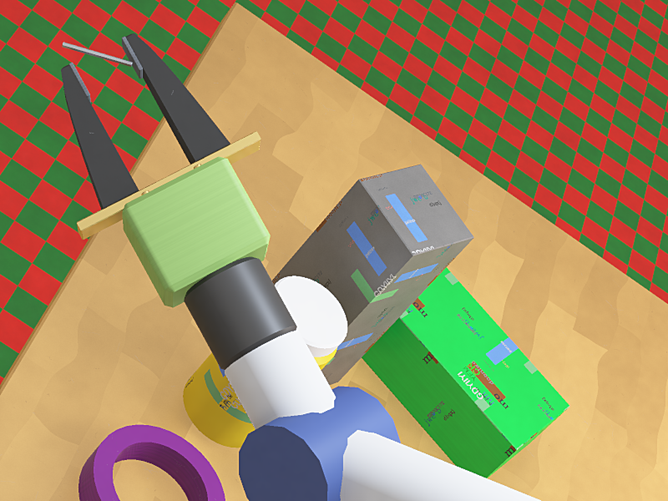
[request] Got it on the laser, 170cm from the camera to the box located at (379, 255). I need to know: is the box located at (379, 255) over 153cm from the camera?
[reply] Yep.
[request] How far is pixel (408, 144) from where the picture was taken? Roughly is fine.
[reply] 218cm.
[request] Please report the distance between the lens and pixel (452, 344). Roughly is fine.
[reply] 189cm.
